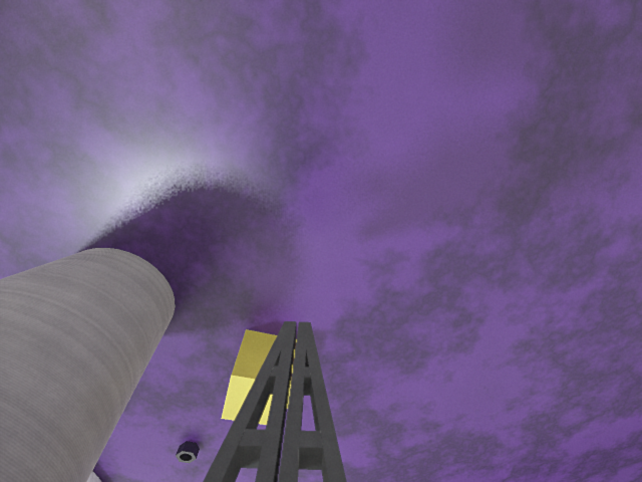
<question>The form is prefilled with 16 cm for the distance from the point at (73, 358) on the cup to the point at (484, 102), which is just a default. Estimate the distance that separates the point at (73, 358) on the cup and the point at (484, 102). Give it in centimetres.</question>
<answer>18.2 cm</answer>
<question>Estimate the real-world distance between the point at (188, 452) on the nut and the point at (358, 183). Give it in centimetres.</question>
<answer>22 cm</answer>
